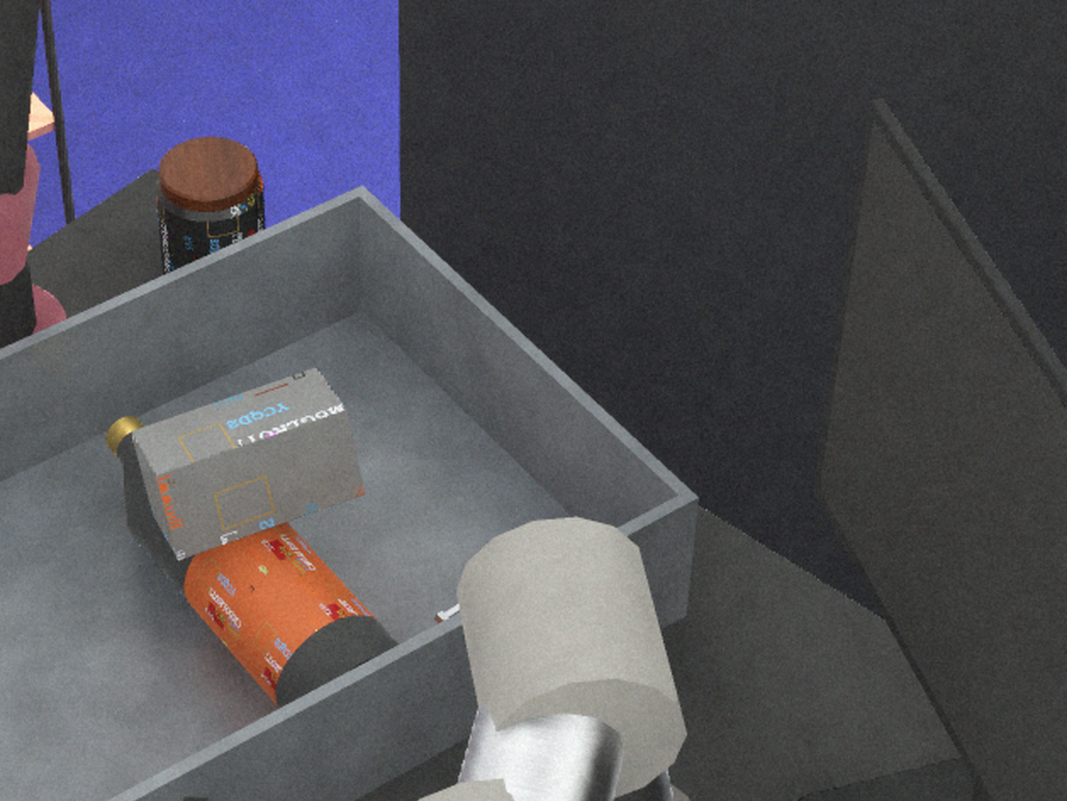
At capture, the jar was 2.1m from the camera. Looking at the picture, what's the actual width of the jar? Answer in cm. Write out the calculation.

Depth = 210.0 cm (your figure)
Opposite edges: (158, 208), (263, 198)
Apparent size = sqrt((263 - 158)^2 + (208 - 198)^2) = 105 px
Focal length: about 2760 px
Physical size = depth * apparent size / focal length = 210.0 * 105 / 2760 = 8.0 cm
